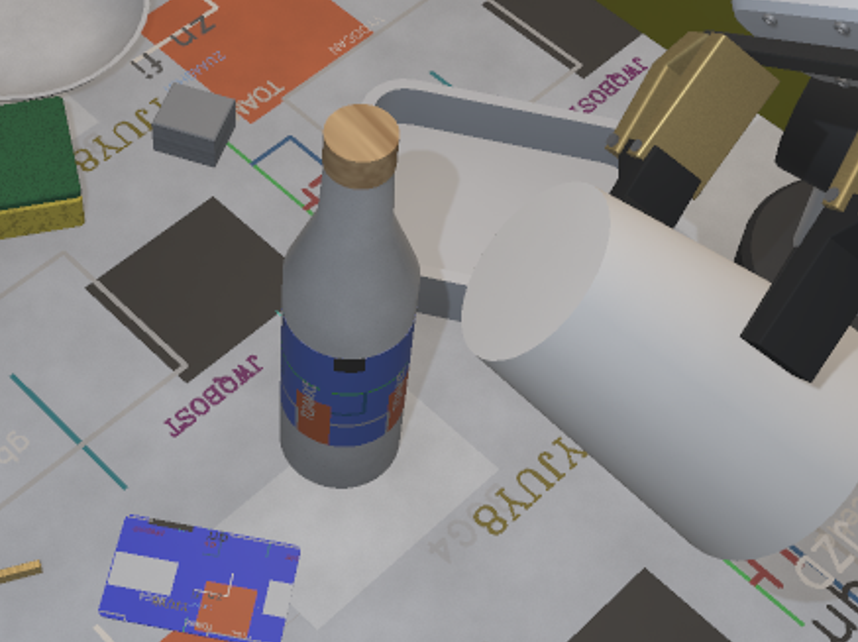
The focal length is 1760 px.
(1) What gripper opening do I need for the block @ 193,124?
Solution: My estimate is 0.041 m.
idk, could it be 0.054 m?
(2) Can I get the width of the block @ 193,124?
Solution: Probably around 0.041 m.
